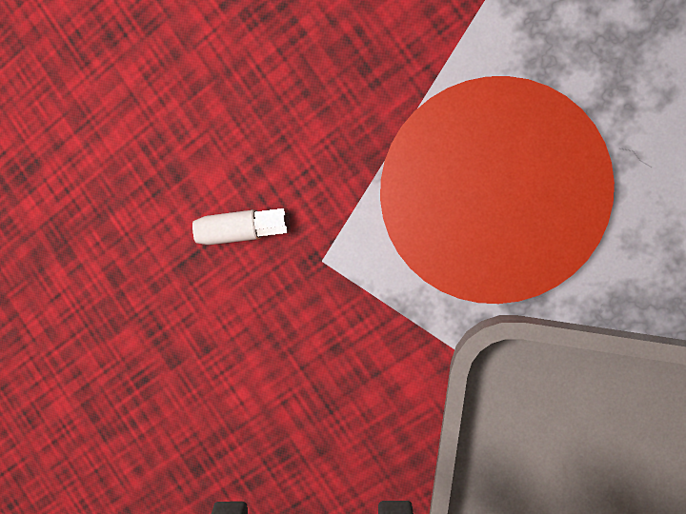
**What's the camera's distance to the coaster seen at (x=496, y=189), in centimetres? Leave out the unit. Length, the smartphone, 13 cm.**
25.4

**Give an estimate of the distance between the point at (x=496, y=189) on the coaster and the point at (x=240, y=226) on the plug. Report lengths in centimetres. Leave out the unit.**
11.8

